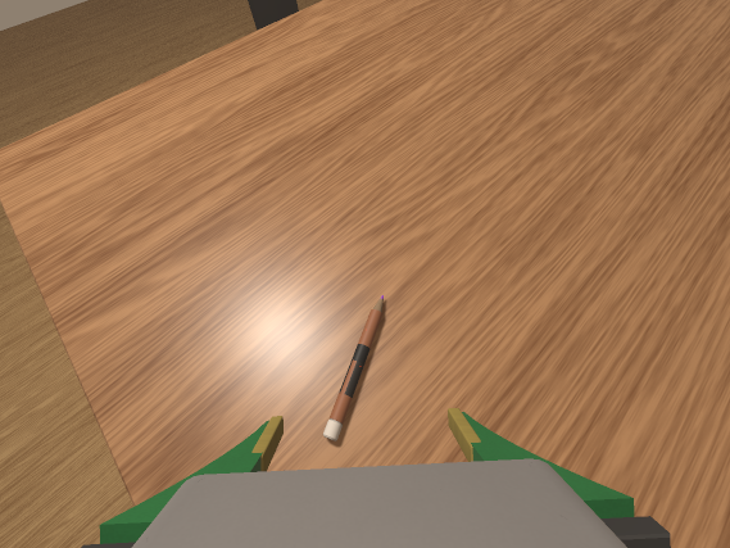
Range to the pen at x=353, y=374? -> ~9.2 in
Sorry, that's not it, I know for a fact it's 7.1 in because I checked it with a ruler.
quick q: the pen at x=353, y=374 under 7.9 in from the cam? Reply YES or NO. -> YES
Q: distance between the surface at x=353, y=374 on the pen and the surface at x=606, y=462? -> ~4.9 in
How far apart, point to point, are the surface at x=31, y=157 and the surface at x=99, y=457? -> ~26.8 in
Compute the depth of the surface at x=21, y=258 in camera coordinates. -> ~41.3 in
